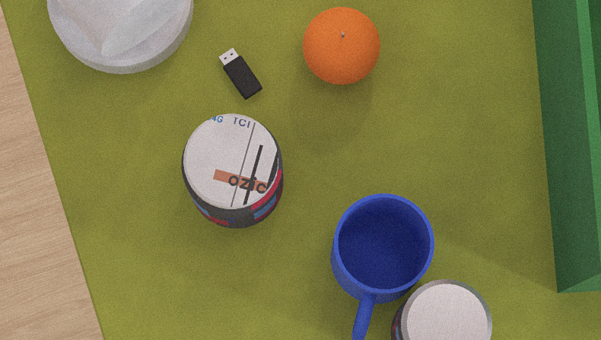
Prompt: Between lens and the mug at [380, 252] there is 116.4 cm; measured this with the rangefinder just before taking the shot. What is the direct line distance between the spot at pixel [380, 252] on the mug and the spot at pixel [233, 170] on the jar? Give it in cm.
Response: 16.4

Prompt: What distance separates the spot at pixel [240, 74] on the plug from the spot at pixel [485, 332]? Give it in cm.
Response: 30.5

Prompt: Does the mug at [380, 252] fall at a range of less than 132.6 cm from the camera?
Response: yes

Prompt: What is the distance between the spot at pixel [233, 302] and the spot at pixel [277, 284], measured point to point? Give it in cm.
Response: 3.8

